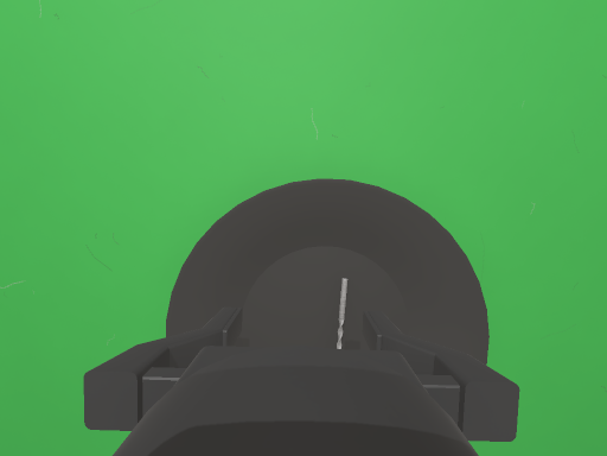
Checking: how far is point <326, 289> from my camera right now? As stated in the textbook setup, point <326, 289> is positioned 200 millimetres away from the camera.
200 millimetres
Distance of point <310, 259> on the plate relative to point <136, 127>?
155 millimetres
